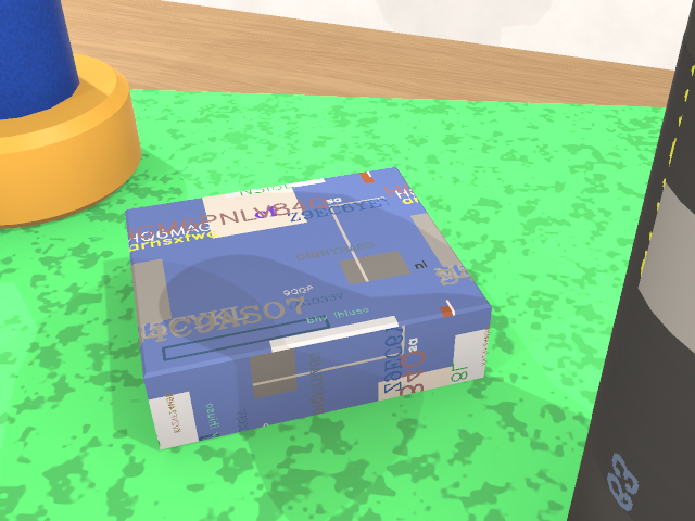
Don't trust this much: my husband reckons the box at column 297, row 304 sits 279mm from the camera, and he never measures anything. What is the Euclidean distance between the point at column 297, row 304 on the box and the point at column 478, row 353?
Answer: 50mm.
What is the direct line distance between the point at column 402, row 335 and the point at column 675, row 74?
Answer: 104mm.
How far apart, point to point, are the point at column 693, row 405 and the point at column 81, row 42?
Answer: 392mm.
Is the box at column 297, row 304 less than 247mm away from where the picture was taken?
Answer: Yep.
